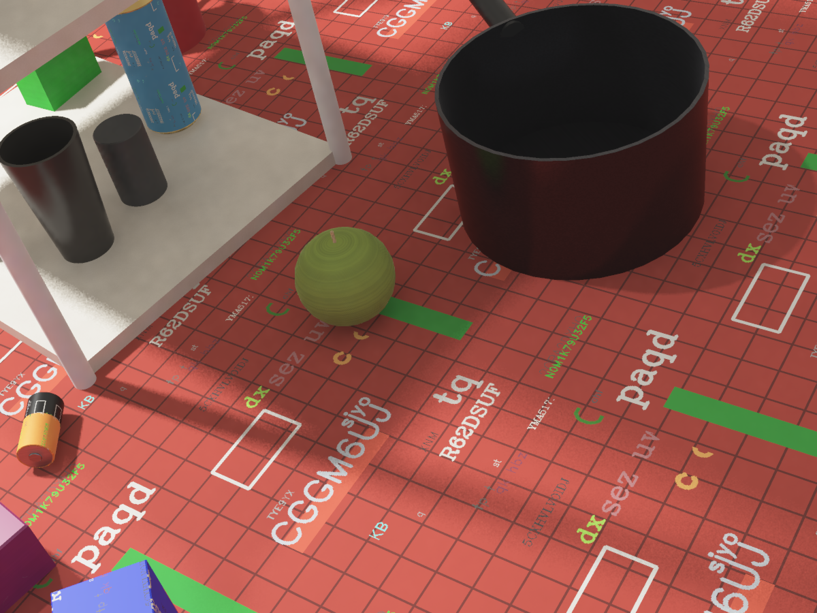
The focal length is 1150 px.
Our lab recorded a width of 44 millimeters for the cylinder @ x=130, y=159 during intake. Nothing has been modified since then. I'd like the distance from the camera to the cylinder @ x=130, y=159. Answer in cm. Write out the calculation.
True size = 4.4 cm (your figure)
Edge pixels: (108, 170), (153, 150)
Apparent size = √((153 - 108)² + (170 - 150)²) = 49 px
Depth = focal length · true size / apparent size = 1150 · 4.4 / 49 = 103.3 cm
